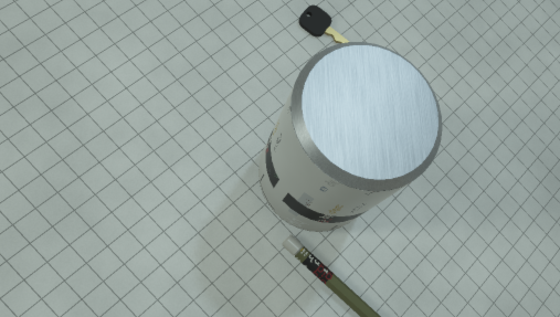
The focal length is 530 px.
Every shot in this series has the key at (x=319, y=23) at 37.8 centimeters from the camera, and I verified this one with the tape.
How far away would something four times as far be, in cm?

151.2 centimeters

